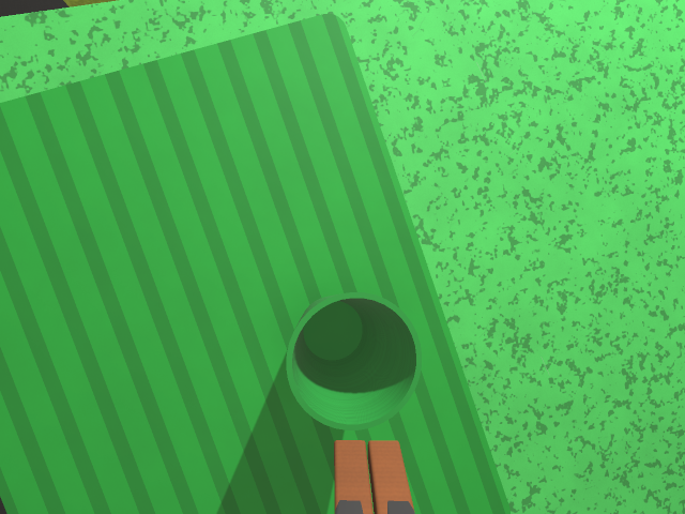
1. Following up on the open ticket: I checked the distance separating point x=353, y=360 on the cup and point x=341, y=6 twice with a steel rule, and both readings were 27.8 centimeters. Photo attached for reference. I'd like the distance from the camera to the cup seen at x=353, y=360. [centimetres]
28 centimeters.
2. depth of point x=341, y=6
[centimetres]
29.6 centimeters.
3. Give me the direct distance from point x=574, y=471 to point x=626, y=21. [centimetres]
39.6 centimeters.
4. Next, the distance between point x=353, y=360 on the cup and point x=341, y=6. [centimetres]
27.8 centimeters.
